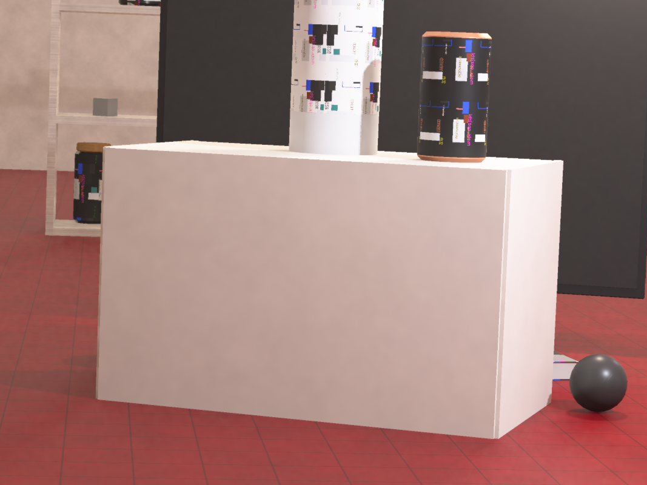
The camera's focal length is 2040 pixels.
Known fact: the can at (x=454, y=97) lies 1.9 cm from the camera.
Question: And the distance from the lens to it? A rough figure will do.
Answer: I think there's been a mix-up: it looks like 1.9 m, not 1.9 cm.

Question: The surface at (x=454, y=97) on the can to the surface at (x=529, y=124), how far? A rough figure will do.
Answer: 0.5 m

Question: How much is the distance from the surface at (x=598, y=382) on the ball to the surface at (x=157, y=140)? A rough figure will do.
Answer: 0.7 m

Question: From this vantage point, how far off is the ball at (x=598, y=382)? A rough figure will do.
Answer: 2 m

